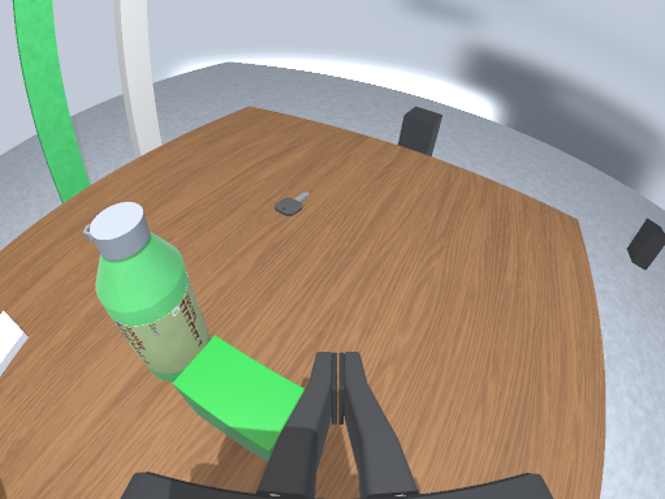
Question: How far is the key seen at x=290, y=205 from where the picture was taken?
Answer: That's 35.5 centimetres.

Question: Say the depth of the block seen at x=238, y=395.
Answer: About 14.6 centimetres.

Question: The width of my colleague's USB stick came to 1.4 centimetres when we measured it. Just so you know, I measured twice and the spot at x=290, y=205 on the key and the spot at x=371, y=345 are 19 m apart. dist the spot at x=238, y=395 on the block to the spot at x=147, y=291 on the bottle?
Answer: Around 7 centimetres, point to point.

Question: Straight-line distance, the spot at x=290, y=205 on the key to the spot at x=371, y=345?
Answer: That 19 m doesn't fit this picture. I'd estimate 18.8 centimetres.

